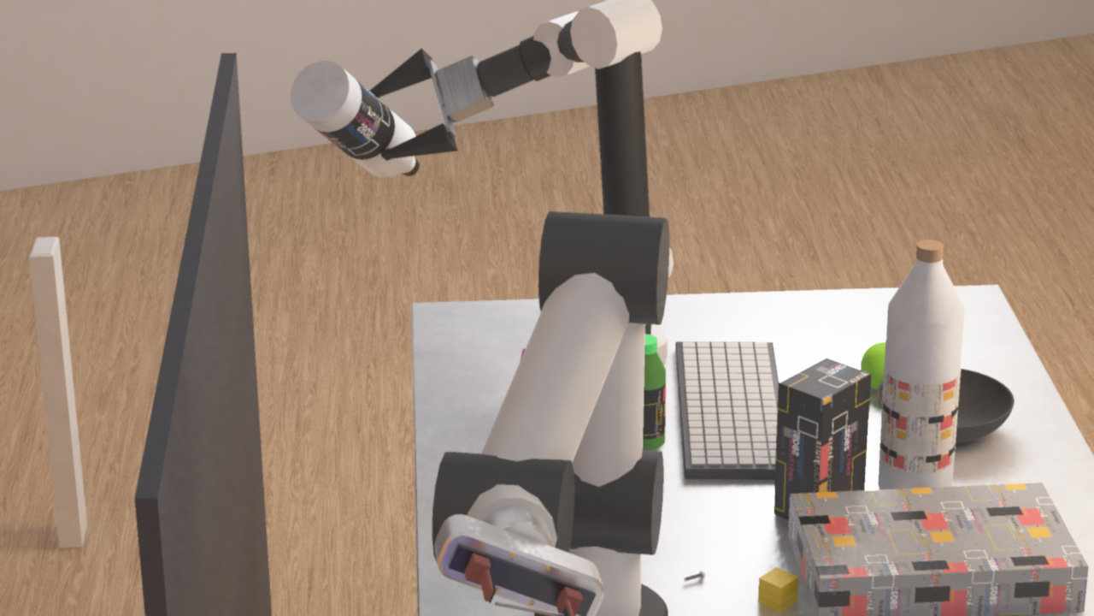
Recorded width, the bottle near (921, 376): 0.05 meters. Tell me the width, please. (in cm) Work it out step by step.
Real size ≈ 5.0 cm, as given
No estimate is needed, so the answer is 5.0 cm.
